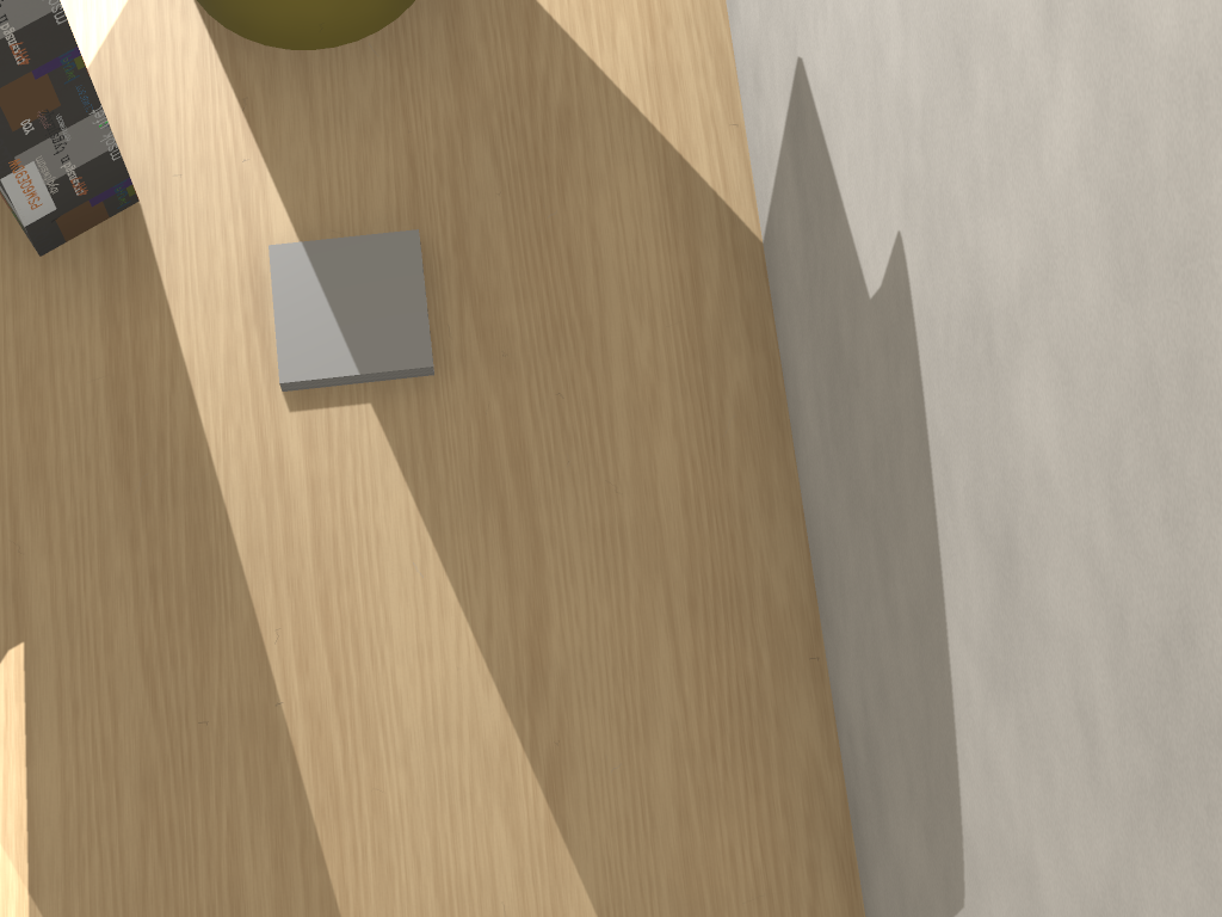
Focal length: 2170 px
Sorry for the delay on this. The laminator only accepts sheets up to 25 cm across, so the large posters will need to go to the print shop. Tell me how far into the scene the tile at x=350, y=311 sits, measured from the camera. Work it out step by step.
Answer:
Physical size ~ 4.7 cm
Edges: (275, 318), (427, 302)
Size in pixels = sqrt((427 - 275)**2 + (318 - 302)**2) = 153 px
Distance from the camera = focal length * physical size / size in pixels = 2170 * 4.7 / 153 = 66.7 cm
